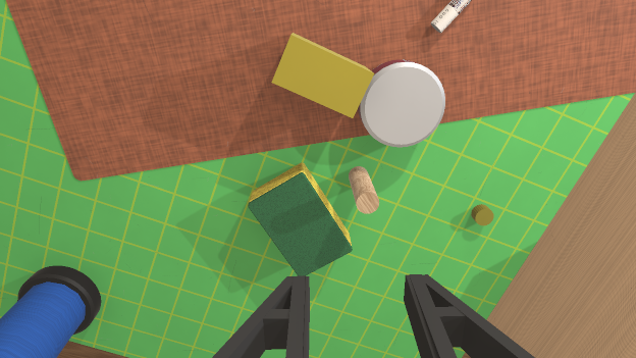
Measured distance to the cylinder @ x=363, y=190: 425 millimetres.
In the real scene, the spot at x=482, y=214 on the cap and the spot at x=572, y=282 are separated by 457 millimetres, point to point.
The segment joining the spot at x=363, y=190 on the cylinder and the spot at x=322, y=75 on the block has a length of 118 millimetres.
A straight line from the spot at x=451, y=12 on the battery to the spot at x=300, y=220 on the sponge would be 263 millimetres long.
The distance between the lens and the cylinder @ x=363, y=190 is 425 millimetres.
